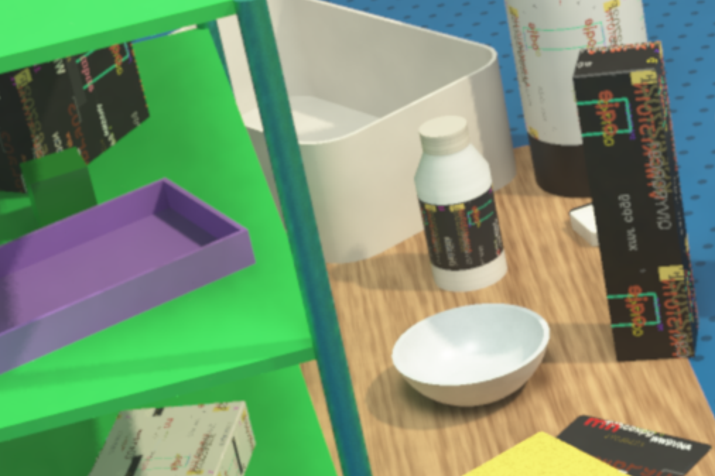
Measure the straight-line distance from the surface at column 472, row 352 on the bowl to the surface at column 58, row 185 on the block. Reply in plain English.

The segment joining the surface at column 472, row 352 on the bowl and the surface at column 58, row 185 on the block has a length of 28.9 cm.

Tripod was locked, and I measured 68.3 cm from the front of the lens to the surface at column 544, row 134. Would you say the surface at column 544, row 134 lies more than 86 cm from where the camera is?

No.

